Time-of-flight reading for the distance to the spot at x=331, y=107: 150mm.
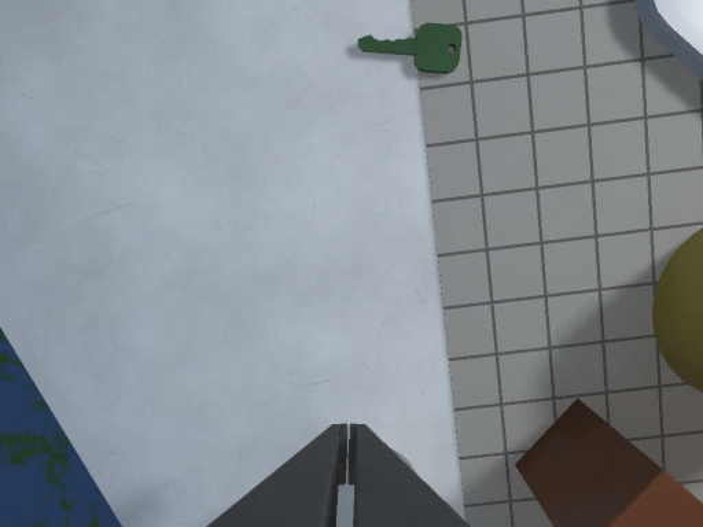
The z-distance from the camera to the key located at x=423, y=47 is 144mm.
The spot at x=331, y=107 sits 150mm from the camera.
